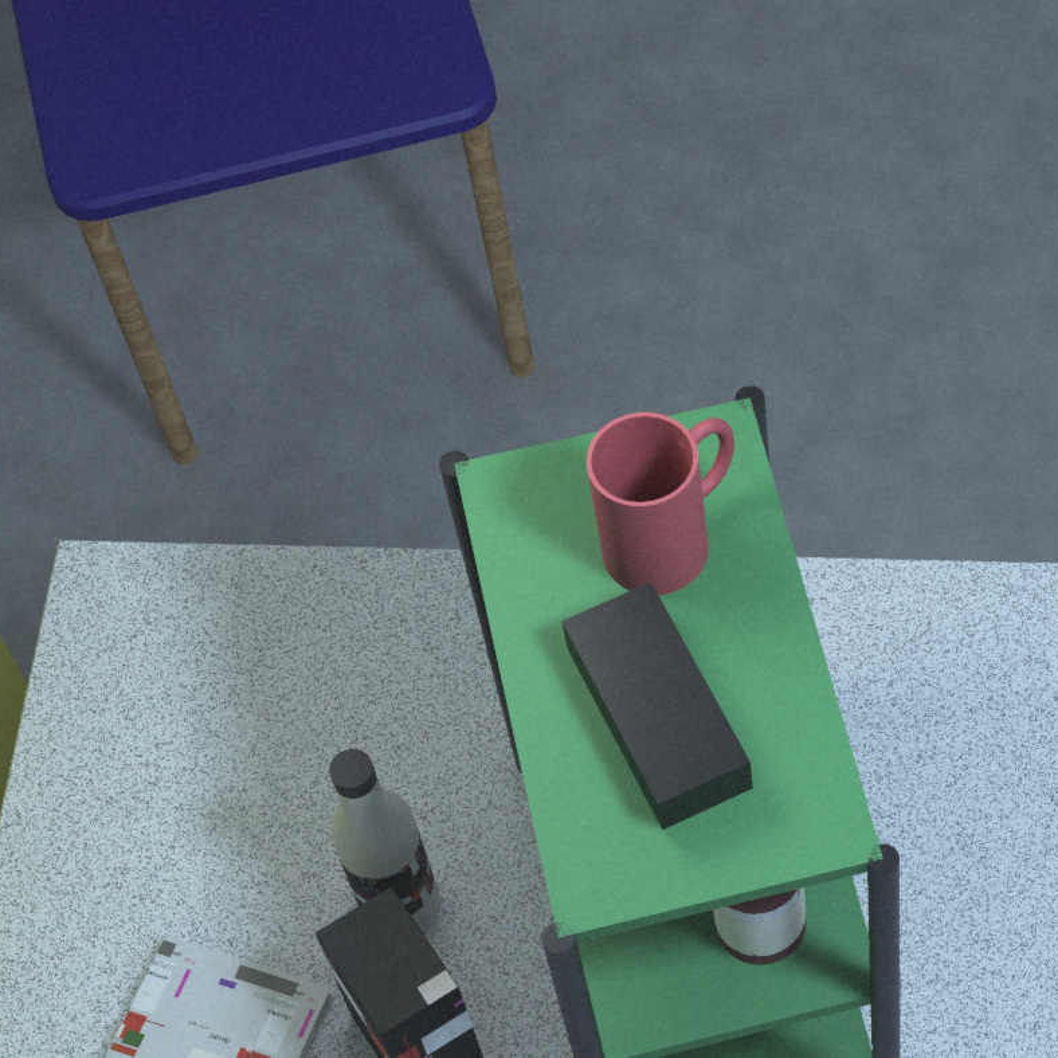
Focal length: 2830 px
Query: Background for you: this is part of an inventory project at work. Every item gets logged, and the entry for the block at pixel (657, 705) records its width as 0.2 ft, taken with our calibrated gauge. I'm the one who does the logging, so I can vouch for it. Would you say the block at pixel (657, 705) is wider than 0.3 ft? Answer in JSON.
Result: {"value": false}
